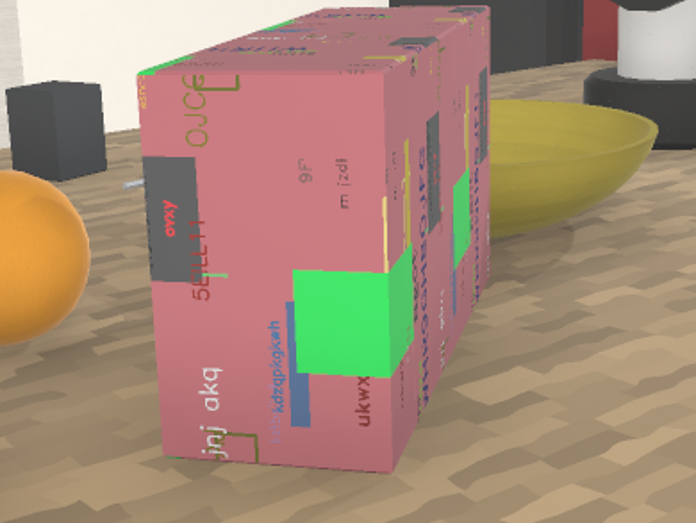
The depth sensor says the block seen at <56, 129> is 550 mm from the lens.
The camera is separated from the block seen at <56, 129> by 550 mm.
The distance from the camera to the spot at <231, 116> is 253 mm.
